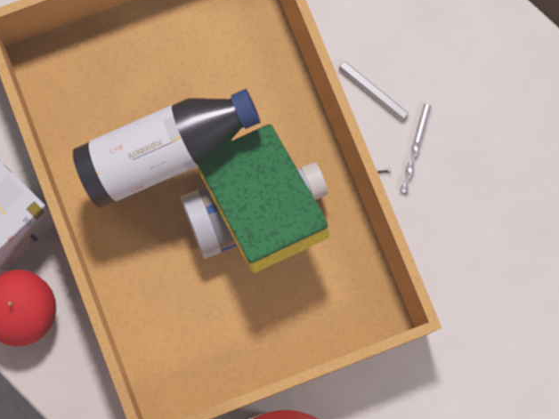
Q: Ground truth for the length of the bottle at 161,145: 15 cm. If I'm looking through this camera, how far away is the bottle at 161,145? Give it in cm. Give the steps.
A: Physical span = 15.0 cm (as stated)
Endpoints: (80, 180), (254, 105)
Span in pixels = sqrt((254 - 80)^2 + (180 - 105)^2) = 189 px
Focal length ≈ 1240 px
Distance = focal length * physical span / span in pixels = 1240 * 15.0 / 189 = 98.4 cm
